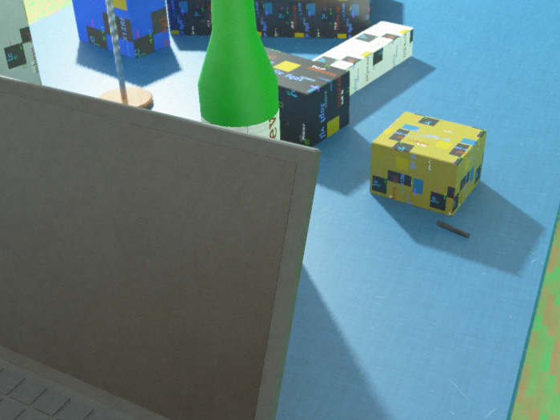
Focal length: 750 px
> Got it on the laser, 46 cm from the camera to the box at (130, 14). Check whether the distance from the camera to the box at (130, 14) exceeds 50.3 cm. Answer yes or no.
no
